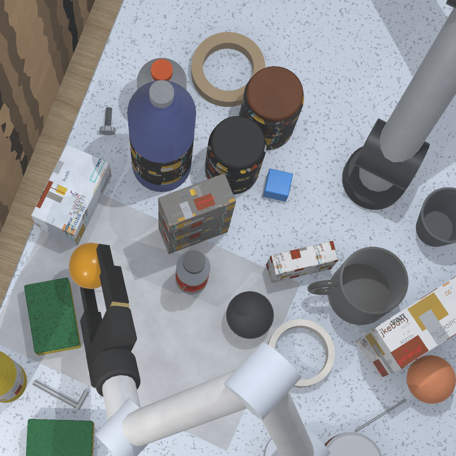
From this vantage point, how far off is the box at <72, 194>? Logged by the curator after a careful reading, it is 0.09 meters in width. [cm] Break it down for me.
True span = 9.0 cm (given)
Edge pixels: (47, 182), (96, 206)
Apparent span = sqrt((96 - 47)**2 + (206 - 182)**2) = 55 px
Focal length ~ 1100 px
Depth = focal length * true span / apparent span = 1100 * 9.0 / 55 = 180.0 cm
